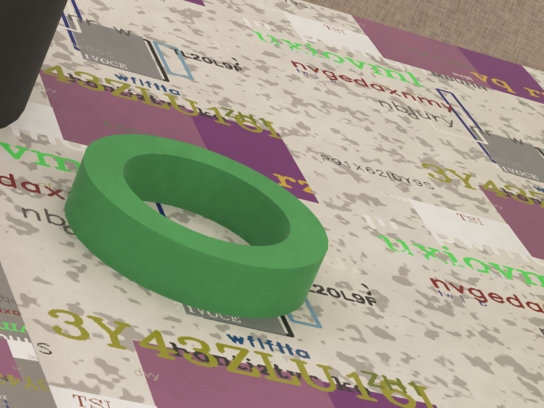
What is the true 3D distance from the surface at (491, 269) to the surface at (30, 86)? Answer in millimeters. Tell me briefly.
~241 mm
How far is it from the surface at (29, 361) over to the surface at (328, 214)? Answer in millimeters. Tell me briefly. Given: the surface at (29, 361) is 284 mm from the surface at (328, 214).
I get 284 mm.
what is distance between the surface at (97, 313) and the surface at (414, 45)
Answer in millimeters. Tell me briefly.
547 mm
